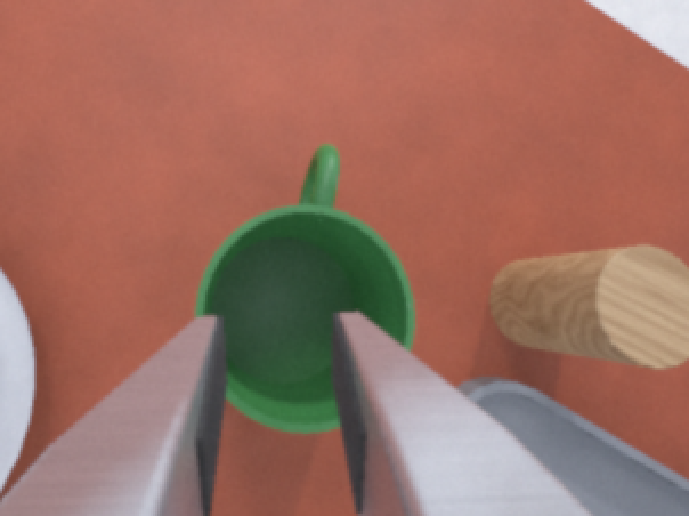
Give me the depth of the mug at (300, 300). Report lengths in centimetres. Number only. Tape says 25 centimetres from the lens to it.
25
